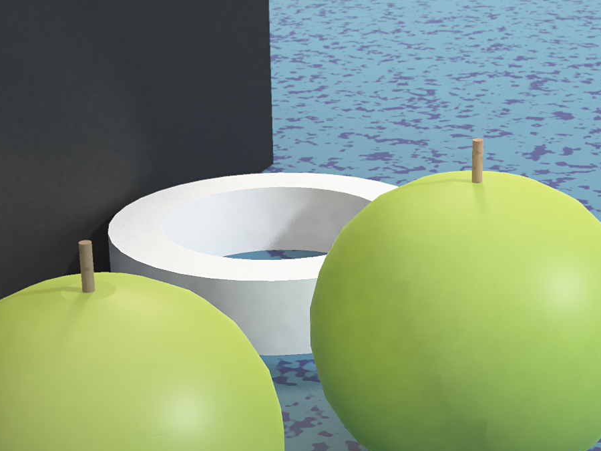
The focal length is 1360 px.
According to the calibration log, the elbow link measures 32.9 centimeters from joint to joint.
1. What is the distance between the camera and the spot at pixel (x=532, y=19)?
92.4 centimeters
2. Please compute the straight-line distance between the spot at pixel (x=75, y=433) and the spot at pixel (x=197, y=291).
16.4 centimeters
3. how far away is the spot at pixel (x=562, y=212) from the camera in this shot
31.3 centimeters
